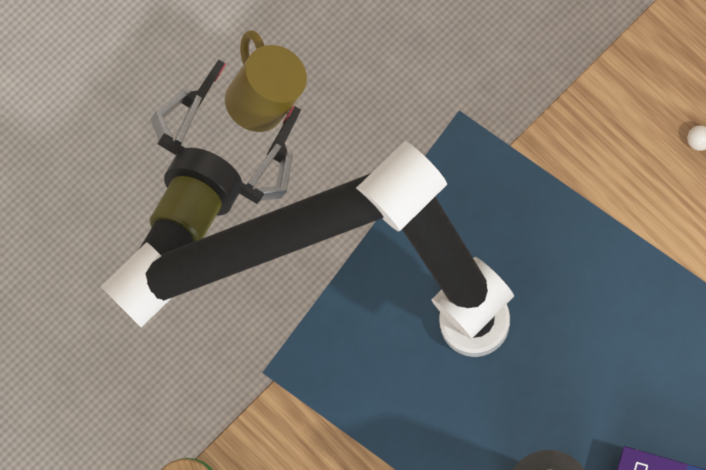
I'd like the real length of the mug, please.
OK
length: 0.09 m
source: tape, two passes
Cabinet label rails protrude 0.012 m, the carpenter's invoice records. 0.09 m
